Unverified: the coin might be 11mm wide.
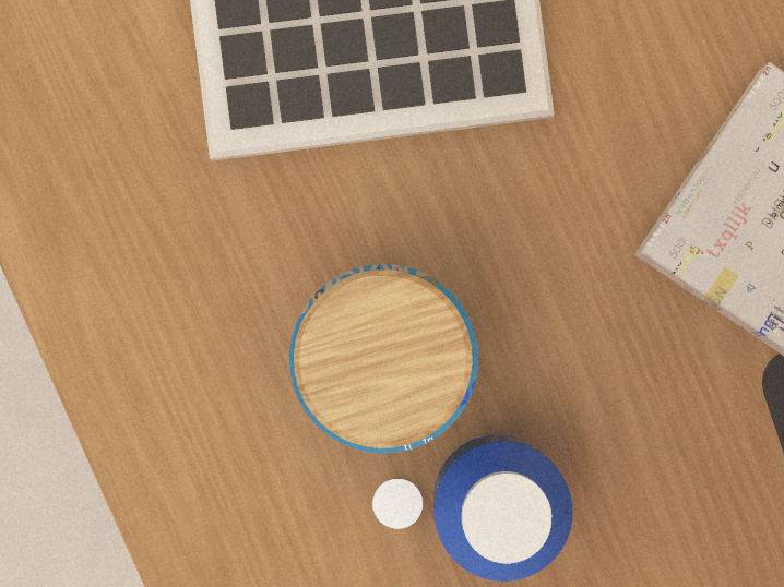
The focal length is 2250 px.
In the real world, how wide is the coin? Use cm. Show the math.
Distance: about 84.9 cm
Edges: (379, 521), (415, 485)
Span in the image = sqrt((415 - 379)^2 + (521 - 485)^2) = 51 px
Actual span = distance * span in the image / focal length = 84.9 * 51 / 2250 = 1.9 cm
